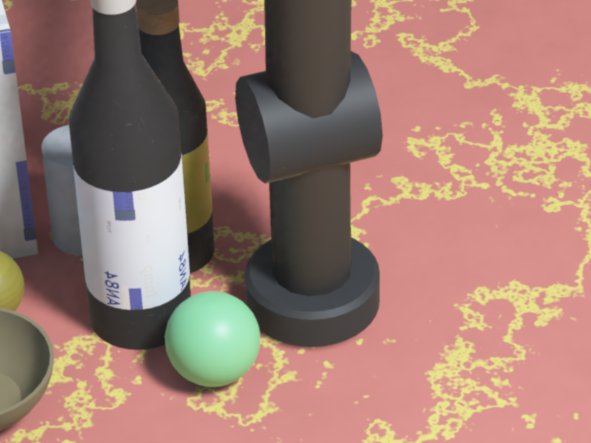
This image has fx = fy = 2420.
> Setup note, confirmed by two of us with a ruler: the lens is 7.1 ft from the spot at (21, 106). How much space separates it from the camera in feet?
7.1 ft
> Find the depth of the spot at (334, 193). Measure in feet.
approximately 6.1 ft
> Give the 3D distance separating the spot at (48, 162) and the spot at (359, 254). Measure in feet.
approximately 0.9 ft
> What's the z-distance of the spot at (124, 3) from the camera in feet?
approximately 5.7 ft
